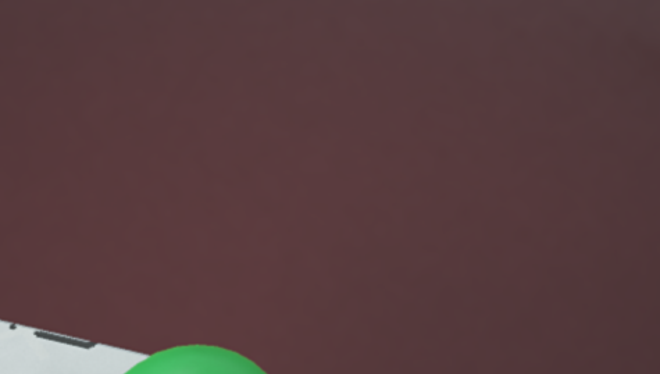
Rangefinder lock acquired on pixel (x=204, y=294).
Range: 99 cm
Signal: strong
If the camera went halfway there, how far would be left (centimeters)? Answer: 49.5
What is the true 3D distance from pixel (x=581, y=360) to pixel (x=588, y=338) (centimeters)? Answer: 6.6
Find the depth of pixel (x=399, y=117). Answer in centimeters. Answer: 162.1
